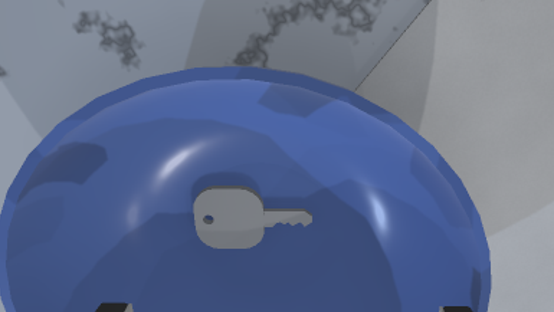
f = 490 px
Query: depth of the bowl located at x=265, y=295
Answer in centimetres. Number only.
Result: 20
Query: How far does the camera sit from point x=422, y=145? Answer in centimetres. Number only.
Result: 12.3
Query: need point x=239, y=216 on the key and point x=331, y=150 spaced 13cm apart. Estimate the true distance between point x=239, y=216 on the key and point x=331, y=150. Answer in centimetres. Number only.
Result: 4.3
